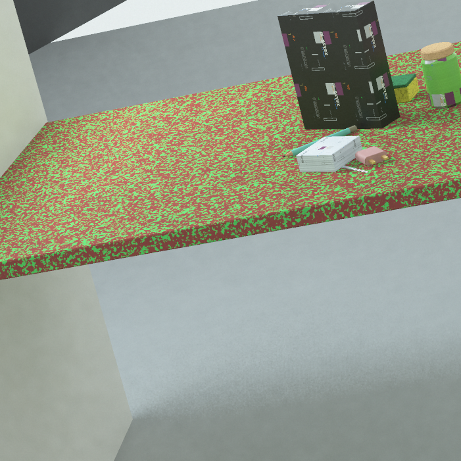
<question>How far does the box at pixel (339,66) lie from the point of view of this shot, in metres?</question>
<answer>3.06m</answer>
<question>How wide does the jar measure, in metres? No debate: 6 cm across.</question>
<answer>0.06m</answer>
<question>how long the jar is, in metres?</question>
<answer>0.11m</answer>
